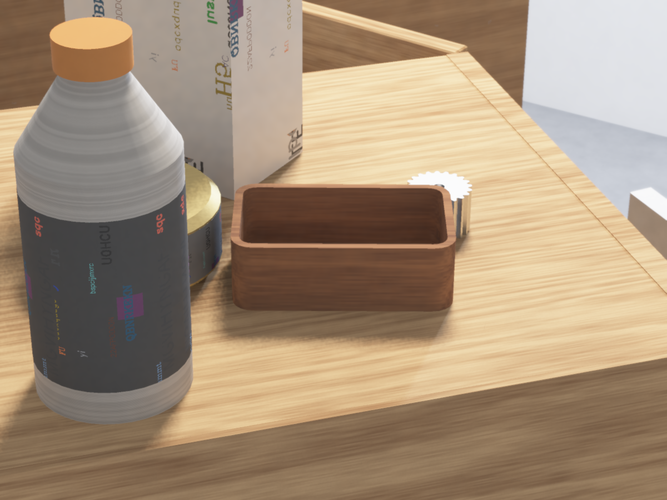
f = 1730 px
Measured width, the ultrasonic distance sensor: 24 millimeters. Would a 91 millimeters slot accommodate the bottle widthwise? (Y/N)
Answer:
Y
